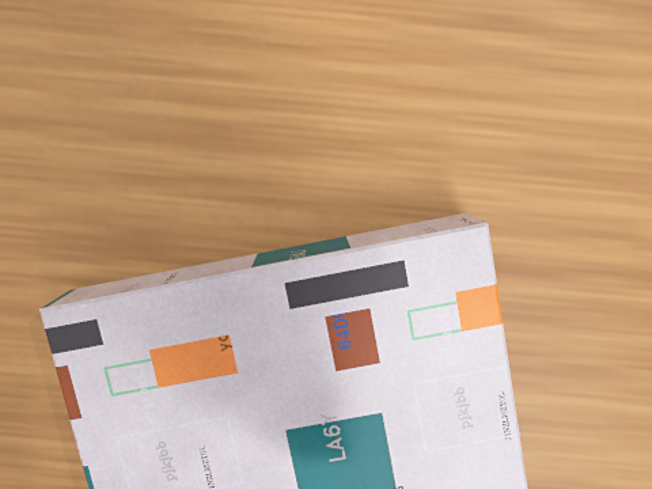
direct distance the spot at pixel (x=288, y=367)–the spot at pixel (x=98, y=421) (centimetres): 5
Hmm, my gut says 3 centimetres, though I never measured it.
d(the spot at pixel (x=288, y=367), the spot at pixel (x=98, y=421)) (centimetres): 5
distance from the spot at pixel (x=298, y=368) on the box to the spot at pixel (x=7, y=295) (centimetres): 9
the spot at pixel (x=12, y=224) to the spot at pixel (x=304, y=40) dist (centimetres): 9
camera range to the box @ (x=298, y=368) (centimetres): 15
